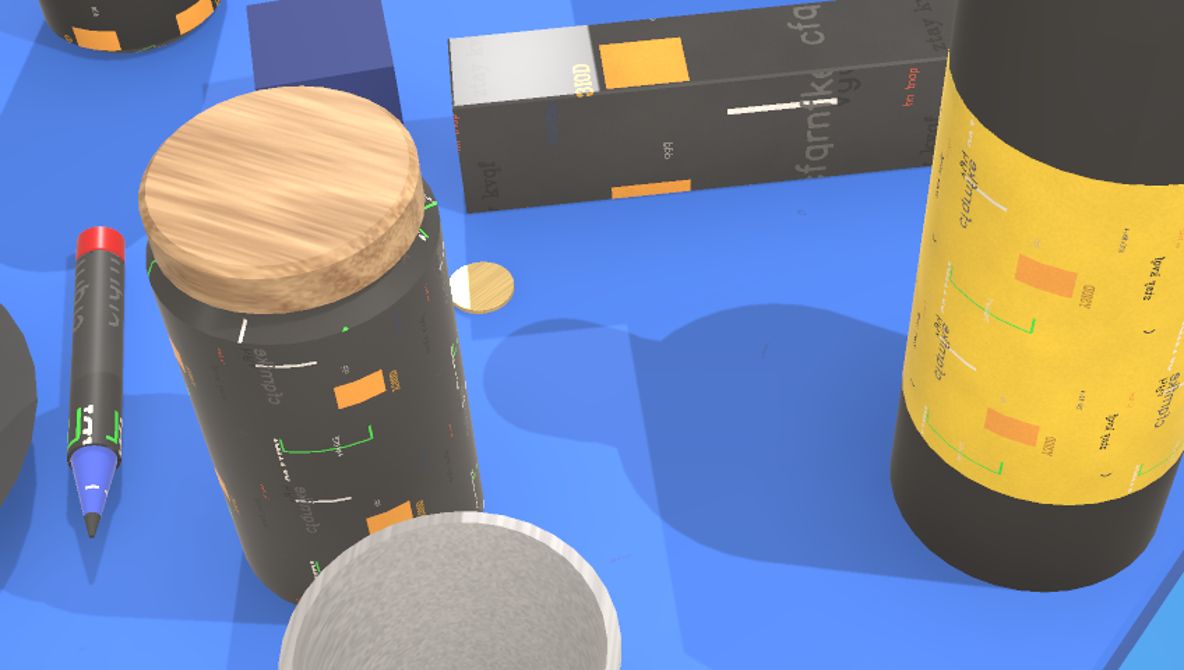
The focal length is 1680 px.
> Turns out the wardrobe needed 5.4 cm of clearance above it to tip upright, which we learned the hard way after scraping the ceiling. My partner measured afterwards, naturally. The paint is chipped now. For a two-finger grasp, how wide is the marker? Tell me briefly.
1.5 cm wide.
